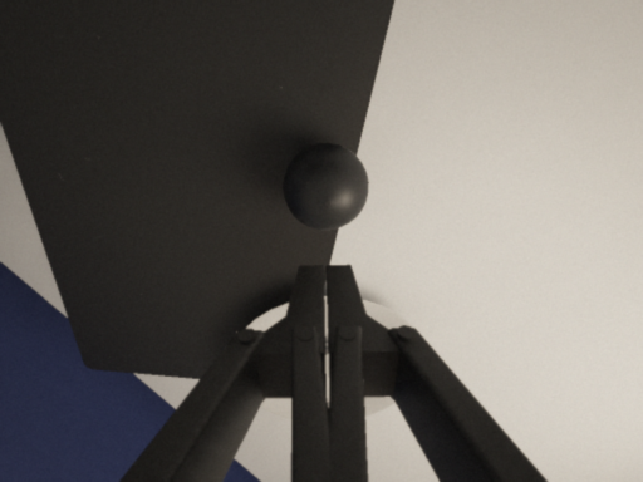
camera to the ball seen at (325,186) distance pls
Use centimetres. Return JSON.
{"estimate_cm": 17.5}
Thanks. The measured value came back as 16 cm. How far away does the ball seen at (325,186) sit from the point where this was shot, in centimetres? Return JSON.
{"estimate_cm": 16}
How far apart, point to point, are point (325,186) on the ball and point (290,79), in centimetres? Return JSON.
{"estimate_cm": 8.1}
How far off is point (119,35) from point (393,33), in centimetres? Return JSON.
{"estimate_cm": 16.7}
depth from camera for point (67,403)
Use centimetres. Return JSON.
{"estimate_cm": 39.7}
